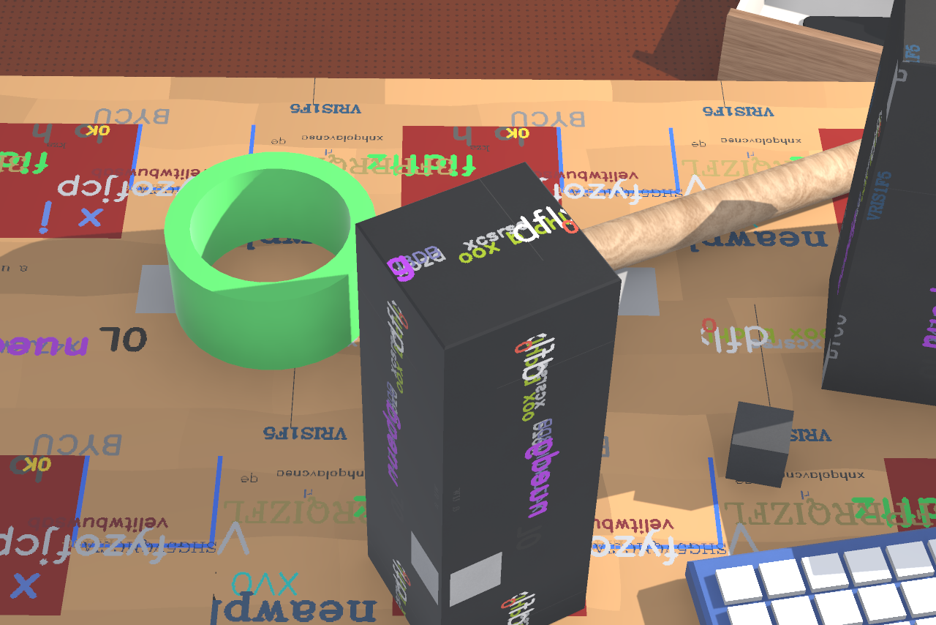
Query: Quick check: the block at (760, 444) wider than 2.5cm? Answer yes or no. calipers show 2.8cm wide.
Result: Yes.
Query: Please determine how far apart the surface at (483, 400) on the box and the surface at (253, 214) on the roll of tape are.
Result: 33.9cm.
